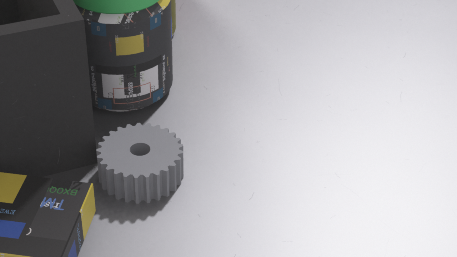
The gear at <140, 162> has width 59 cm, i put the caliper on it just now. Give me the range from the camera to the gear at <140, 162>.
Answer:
573 millimetres
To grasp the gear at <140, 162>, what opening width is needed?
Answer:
I think there's been a mix-up: it looks like 59 millimetres, not 59 cm.
